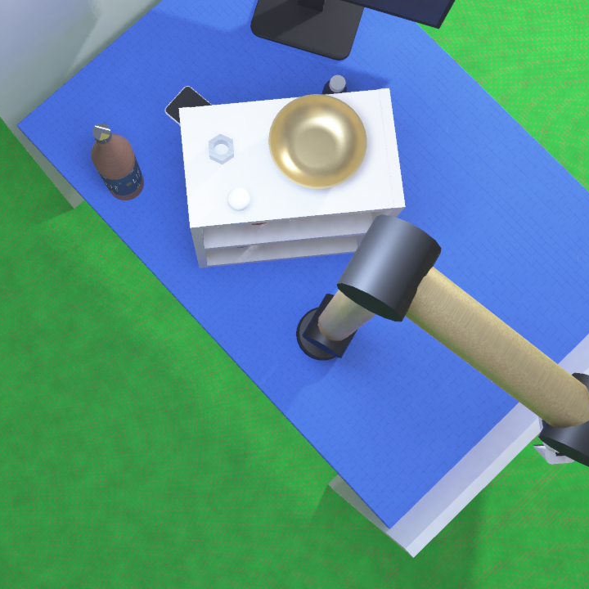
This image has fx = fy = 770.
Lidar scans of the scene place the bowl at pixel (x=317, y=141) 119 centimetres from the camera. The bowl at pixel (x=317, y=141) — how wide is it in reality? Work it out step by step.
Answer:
Distance from the camera = 119.0 cm (given)
Edges: (268, 141), (366, 141)
Span in pixels = 366 - 268 = 98 px
True span = distance from the camera × span in pixels / focal length = 119.0 × 98 / 770 = 15.1 cm
